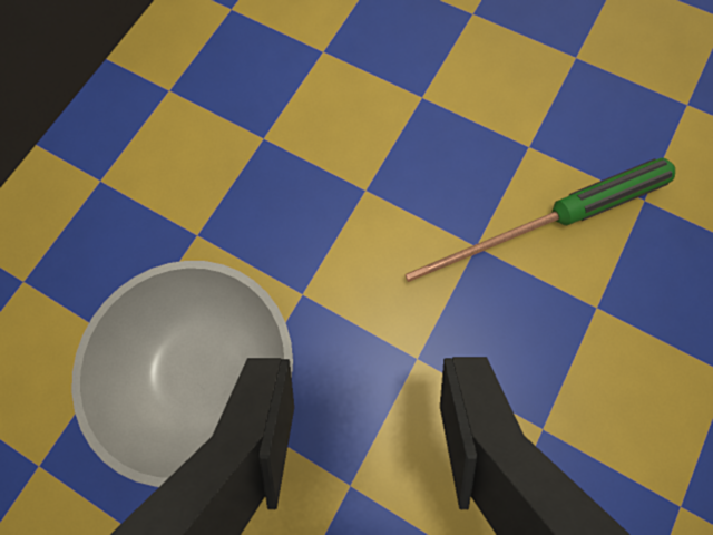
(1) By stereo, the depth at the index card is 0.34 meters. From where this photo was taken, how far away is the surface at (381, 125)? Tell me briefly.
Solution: The surface at (381, 125) sits 0.229 meters from the camera.
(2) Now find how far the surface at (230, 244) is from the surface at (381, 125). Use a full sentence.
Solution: The straight-line distance between the surface at (381, 125) and the surface at (230, 244) is 0.091 meters.
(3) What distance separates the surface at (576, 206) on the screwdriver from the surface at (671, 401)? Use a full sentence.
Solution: Between the surface at (576, 206) on the screwdriver and the surface at (671, 401), the distance is 0.086 meters.
